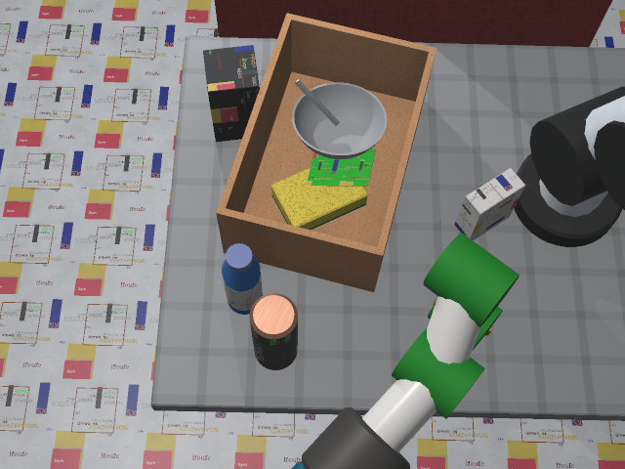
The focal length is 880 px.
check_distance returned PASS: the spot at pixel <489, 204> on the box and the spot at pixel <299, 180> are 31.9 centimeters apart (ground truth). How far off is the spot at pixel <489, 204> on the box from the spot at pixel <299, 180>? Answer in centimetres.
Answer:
31.9 centimeters
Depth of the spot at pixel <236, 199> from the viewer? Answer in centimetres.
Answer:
140.1 centimeters
